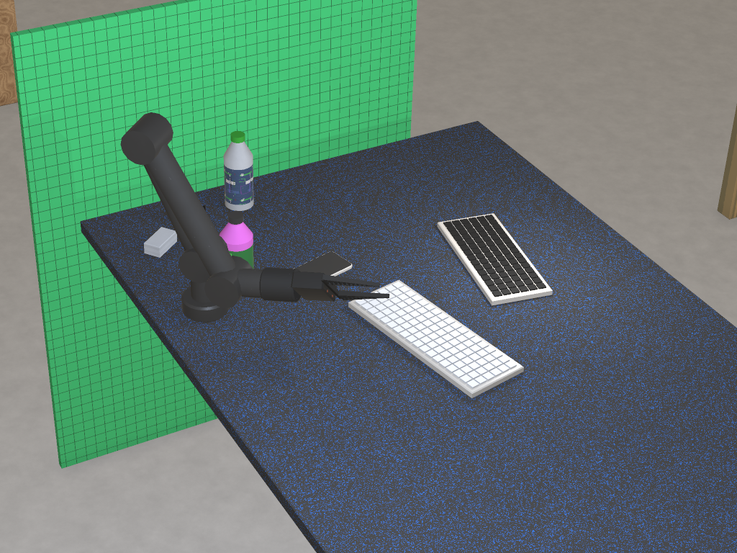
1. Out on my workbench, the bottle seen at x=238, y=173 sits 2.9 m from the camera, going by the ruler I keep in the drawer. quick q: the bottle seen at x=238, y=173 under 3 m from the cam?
yes
